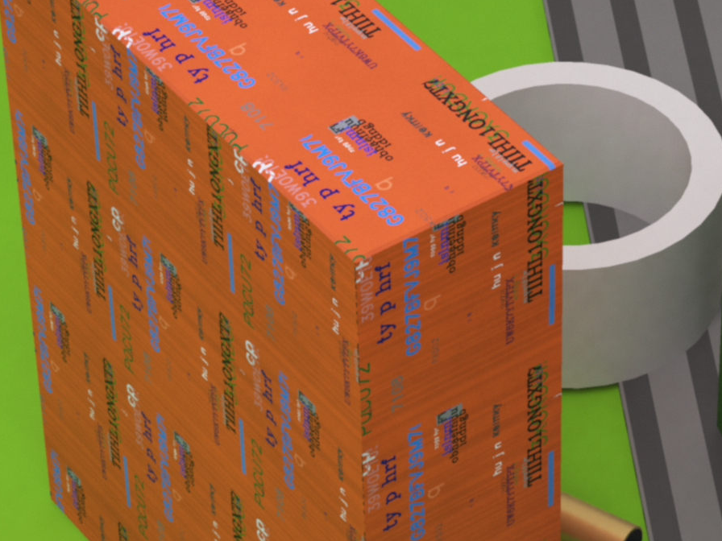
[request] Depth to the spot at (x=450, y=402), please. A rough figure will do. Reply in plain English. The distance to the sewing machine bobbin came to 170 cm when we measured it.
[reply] I'd say 104 cm.
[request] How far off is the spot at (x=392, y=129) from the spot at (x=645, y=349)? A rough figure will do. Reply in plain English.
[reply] approx 26 cm
